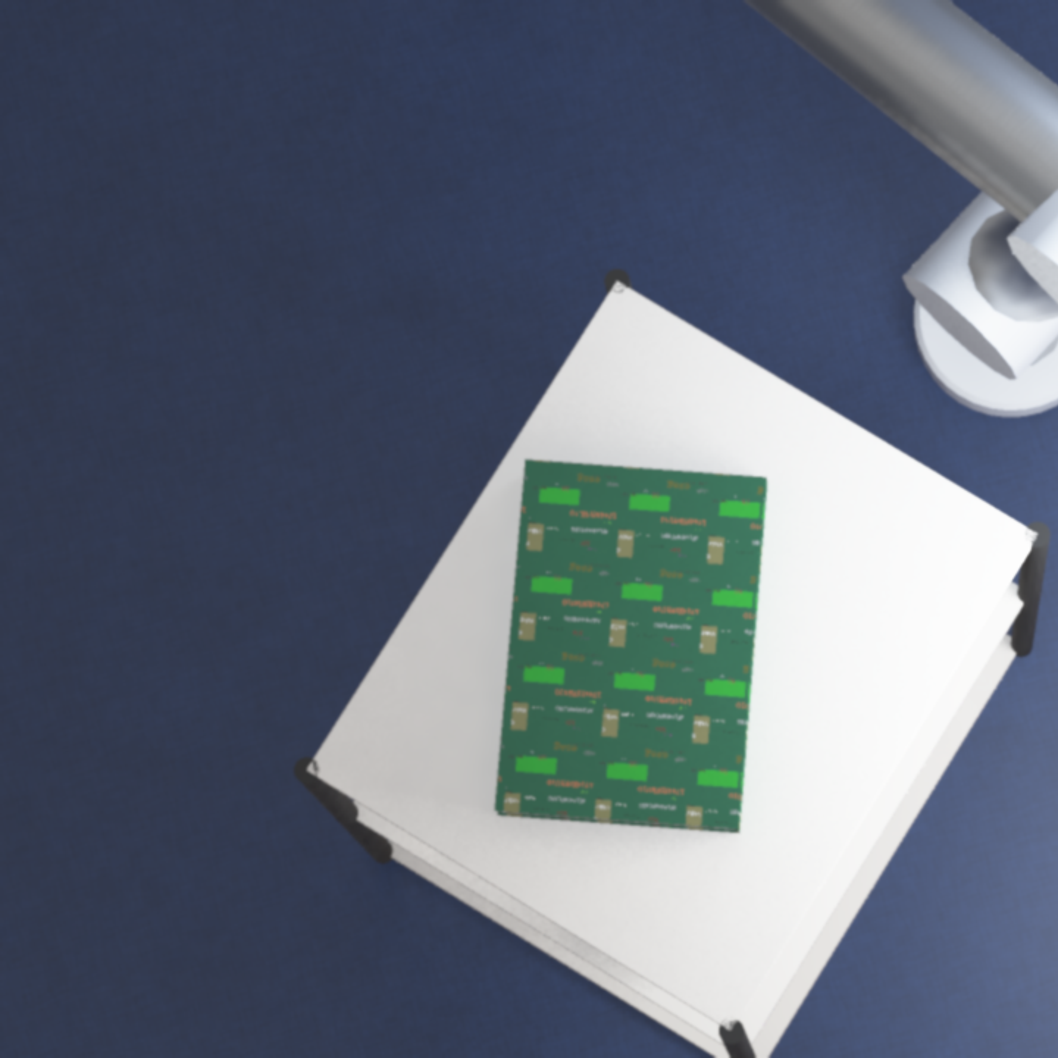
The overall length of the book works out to 23 centimeters.
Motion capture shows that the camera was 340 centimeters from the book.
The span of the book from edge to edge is 15 centimeters.
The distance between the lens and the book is 340 centimeters.
